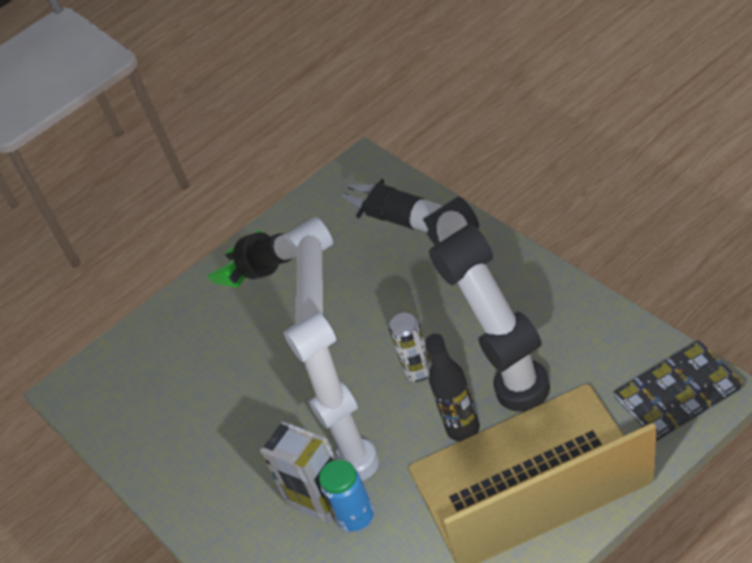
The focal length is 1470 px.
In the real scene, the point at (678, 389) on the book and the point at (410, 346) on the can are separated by 0.46 m, point to point.
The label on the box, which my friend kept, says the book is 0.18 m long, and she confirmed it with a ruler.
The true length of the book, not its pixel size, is 0.18 m.
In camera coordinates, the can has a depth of 2.56 m.
